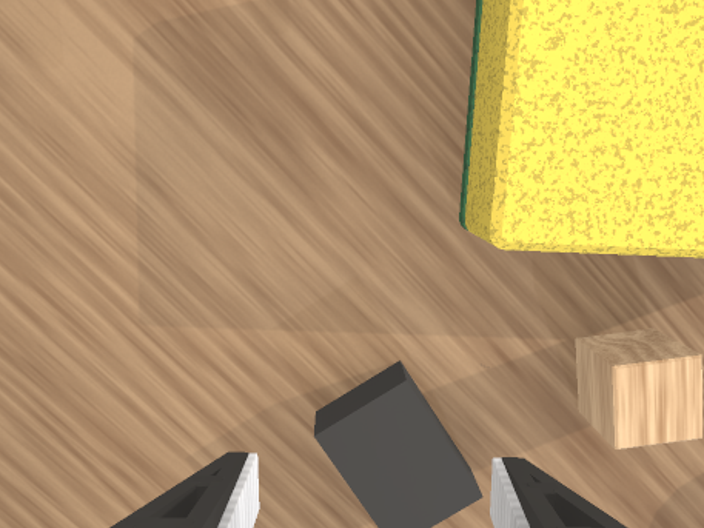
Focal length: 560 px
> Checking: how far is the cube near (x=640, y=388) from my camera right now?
Approximately 13.7 centimeters.
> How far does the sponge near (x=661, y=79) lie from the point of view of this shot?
11.2 centimeters or so.
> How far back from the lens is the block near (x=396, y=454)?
About 14.7 centimeters from the camera.
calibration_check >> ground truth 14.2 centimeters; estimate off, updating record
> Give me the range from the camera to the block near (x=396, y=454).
The answer is 14.2 centimeters.
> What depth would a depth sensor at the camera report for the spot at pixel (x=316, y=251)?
That's 14.5 centimeters.
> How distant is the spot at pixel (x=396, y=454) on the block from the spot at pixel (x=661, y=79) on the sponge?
I get 10.4 centimeters.
